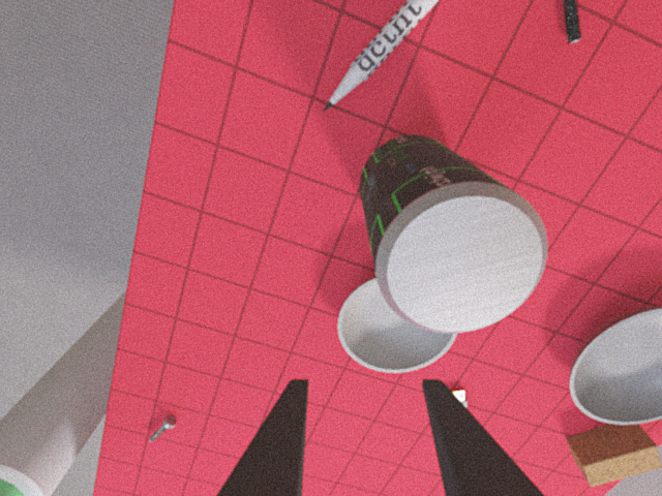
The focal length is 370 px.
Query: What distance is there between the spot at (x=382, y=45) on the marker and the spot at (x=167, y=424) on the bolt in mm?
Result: 349
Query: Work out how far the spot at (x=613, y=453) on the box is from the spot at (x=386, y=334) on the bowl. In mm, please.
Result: 231
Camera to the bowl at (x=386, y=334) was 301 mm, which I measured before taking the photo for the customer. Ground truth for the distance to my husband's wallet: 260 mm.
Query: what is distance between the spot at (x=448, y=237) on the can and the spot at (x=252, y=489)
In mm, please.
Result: 99
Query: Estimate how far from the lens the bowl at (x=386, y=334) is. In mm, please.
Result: 301
